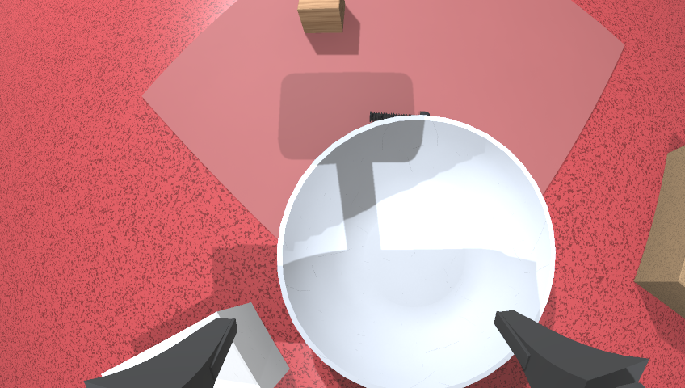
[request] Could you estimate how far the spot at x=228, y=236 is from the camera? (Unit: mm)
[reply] 229 millimetres
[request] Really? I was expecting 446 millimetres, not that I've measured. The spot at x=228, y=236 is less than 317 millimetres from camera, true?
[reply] yes
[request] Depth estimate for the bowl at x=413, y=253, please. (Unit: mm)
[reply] 210 millimetres
